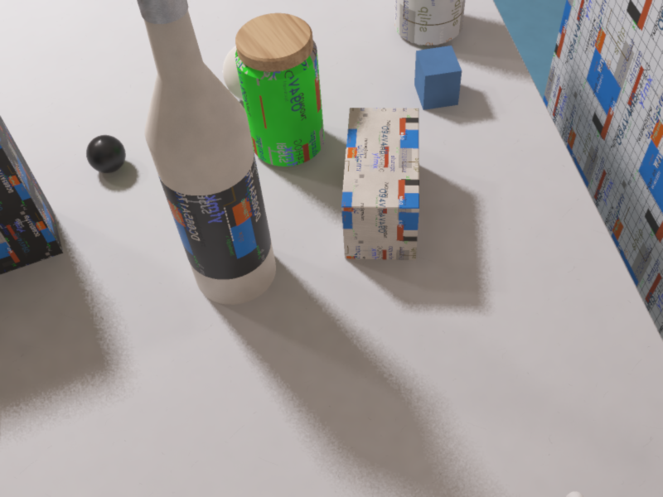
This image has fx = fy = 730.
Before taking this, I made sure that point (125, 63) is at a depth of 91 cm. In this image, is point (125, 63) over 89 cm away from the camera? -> yep
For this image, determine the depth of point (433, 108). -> approx. 83 cm
